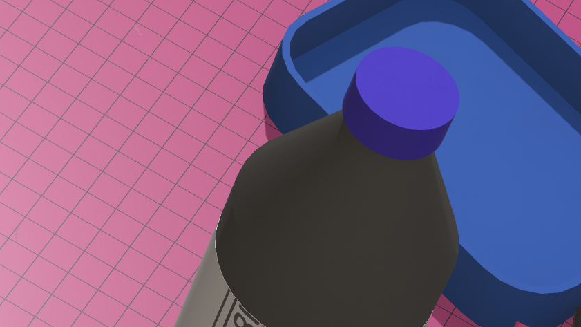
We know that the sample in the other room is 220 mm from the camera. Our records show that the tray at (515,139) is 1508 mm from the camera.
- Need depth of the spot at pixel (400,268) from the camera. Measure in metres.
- 1.195m
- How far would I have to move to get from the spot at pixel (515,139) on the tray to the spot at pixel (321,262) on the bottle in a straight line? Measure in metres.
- 0.334m
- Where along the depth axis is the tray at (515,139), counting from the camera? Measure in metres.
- 1.508m
